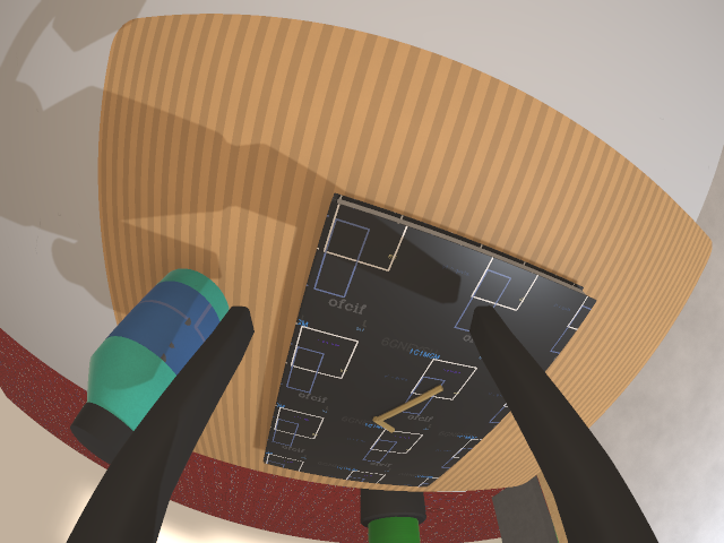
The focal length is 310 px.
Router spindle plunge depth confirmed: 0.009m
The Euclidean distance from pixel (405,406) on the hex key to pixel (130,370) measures 0.157m.
